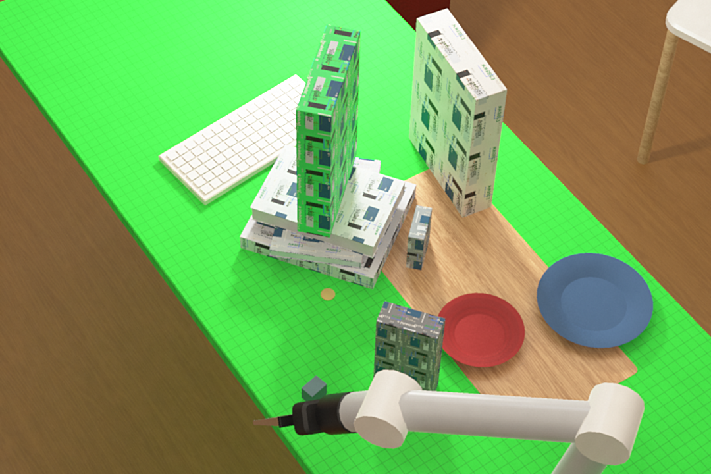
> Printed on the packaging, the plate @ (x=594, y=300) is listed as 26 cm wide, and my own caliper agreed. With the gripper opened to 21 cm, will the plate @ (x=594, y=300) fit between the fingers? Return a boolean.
False
